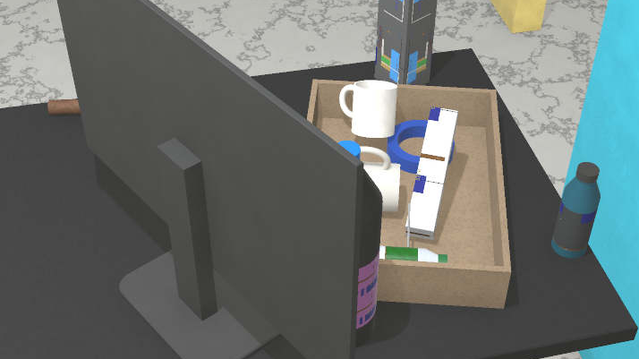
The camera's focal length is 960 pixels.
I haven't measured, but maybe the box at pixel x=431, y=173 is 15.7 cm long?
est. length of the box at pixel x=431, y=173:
20.3 cm
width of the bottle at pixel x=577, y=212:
5 cm
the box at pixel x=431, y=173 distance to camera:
141.3 cm
